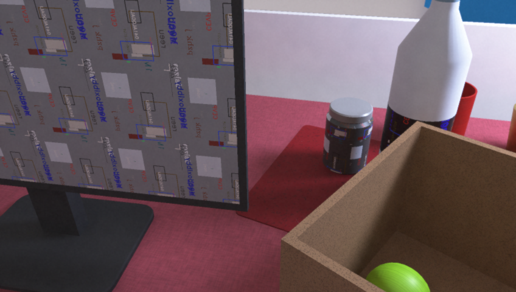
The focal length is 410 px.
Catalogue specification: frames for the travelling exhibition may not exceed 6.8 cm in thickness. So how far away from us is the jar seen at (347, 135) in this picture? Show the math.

Actual size ~ 12.8 cm
Edges: (340, 174), (353, 97)
Size in pixels = sqrt((353 - 340)**2 + (174 - 97)**2) = 78 px
Distance from the camera = focal length * actual size / size in pixels = 410 * 12.8 / 78 = 67.3 cm
